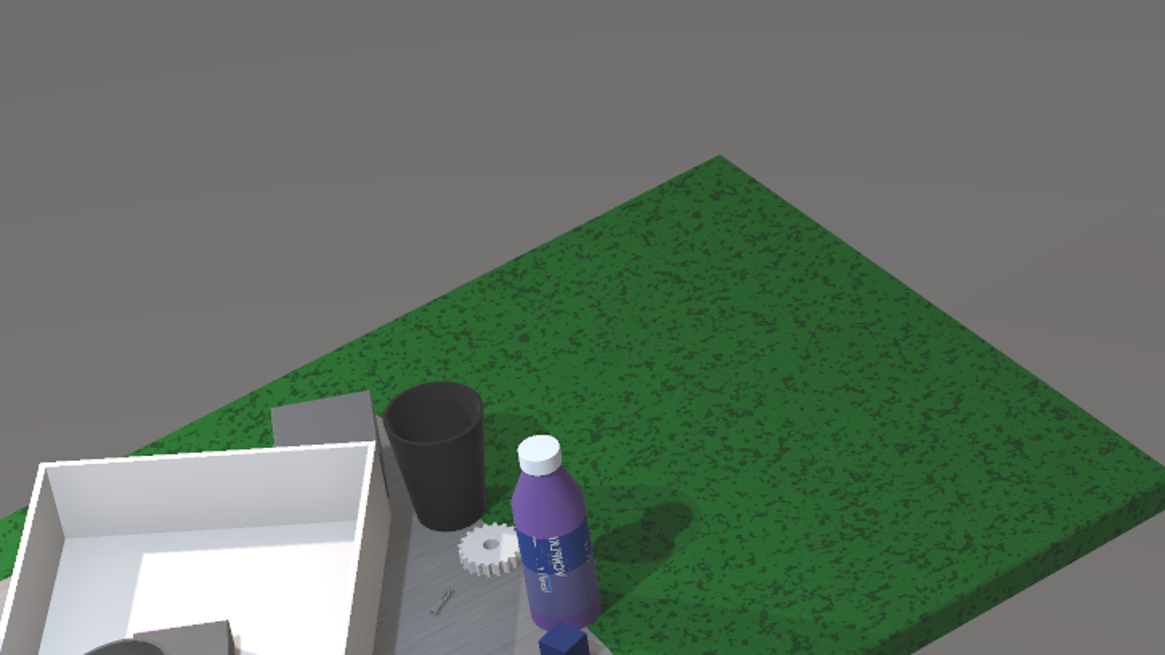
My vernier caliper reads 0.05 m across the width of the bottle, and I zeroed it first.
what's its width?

0.05 m

